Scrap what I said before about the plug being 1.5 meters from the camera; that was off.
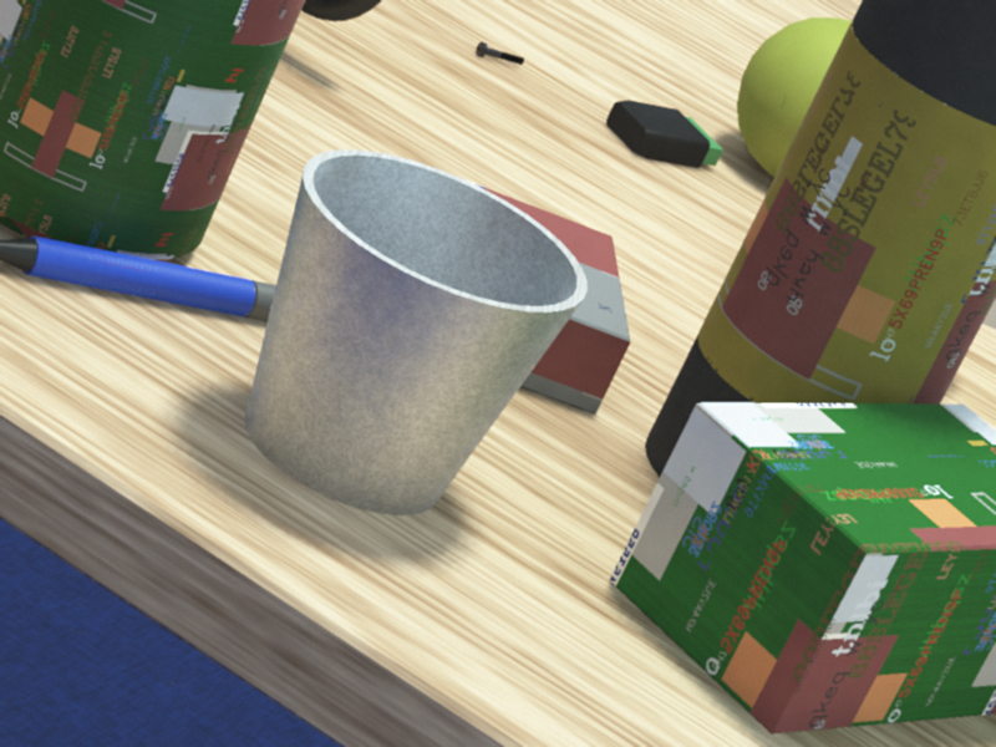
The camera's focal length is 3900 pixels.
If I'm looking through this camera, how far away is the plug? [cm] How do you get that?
Real size: about 4.3 cm
Edge pixels: (607, 123), (717, 144)
Apparent size = sqrt((717 - 607)^2 + (144 - 123)^2) = 112 px
Depth = focal length * real size / apparent size = 3900 * 4.3 / 112 = 149.7 cm
